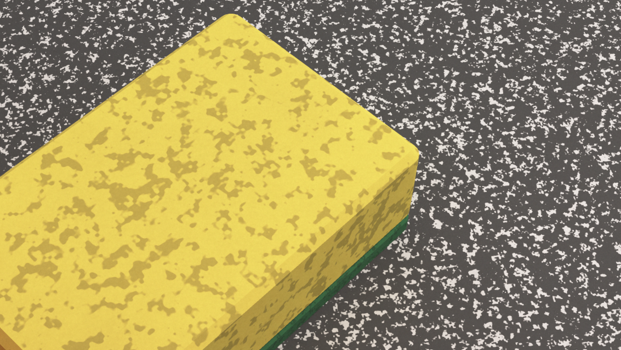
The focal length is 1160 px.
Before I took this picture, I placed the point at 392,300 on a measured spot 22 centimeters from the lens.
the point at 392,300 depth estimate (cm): 22
